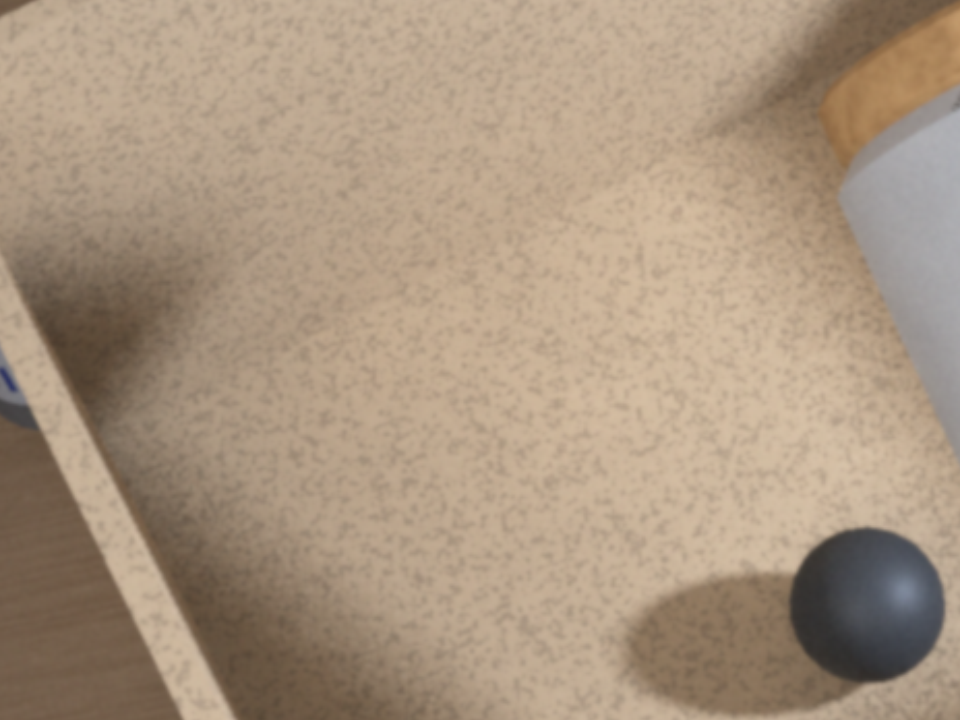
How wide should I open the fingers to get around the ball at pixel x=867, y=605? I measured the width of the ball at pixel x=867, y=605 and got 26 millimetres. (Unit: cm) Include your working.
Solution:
True size = 2.6 cm (as stated)
So the width is 2.6 cm.
